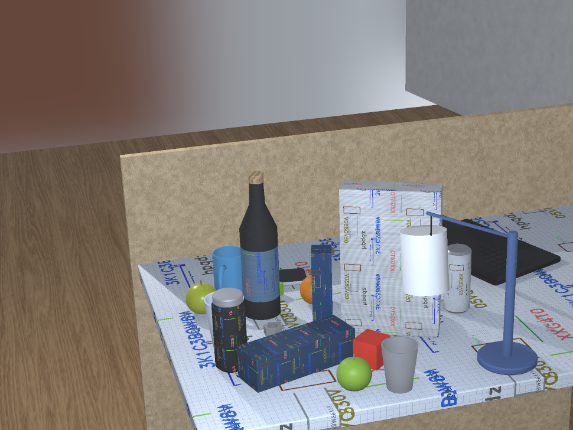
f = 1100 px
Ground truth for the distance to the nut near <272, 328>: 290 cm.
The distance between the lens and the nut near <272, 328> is 290 cm.
